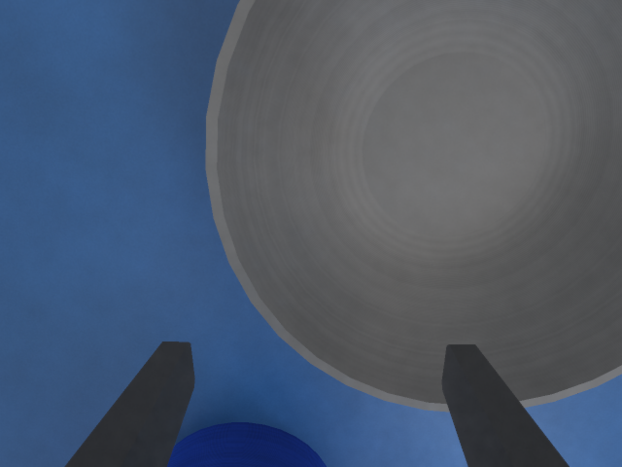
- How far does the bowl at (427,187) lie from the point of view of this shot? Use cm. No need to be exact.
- 16 centimetres.
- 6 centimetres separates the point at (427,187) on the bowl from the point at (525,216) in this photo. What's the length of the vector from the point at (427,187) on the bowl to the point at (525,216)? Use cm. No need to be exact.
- 6 centimetres.
